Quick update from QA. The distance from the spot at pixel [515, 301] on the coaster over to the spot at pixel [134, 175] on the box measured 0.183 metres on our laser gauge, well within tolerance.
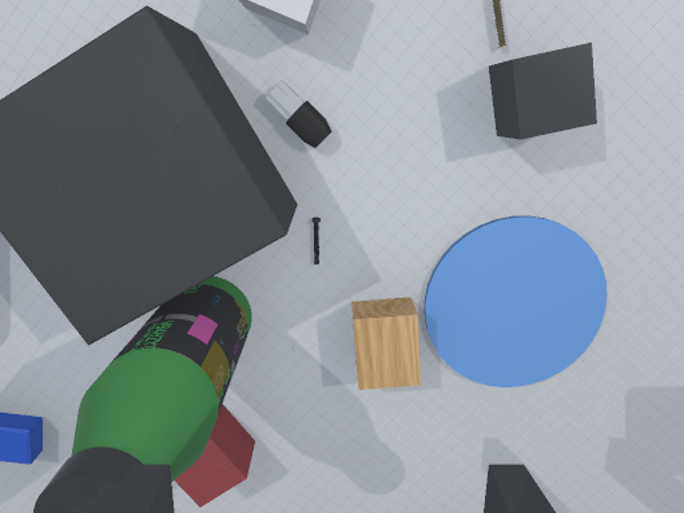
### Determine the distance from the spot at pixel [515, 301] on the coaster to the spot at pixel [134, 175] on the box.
0.183 metres

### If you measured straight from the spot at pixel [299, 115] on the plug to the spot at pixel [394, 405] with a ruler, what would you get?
0.157 metres

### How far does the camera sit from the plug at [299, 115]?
0.22 metres

